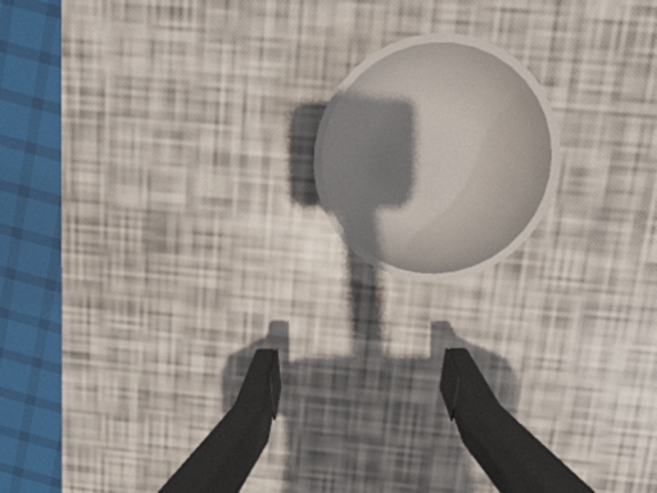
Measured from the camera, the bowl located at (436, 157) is 0.154 metres away.
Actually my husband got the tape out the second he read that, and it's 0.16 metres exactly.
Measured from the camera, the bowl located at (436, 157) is 0.16 metres away.
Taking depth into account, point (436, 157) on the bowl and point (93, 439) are 0.222 metres apart.
